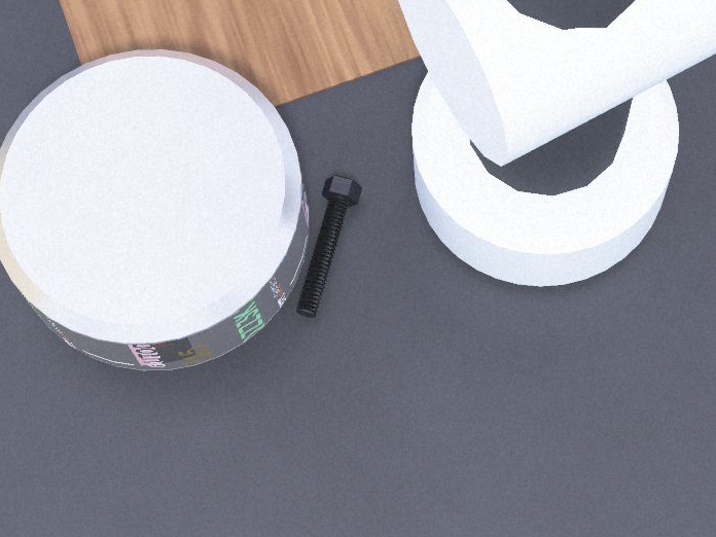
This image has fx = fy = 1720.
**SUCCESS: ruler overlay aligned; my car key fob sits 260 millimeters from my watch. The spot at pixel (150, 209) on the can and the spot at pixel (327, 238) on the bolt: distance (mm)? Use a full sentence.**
The distance from the spot at pixel (150, 209) on the can to the spot at pixel (327, 238) on the bolt is 54 millimeters.

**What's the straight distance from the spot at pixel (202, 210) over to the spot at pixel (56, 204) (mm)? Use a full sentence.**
The distance from the spot at pixel (202, 210) to the spot at pixel (56, 204) is 39 millimeters.

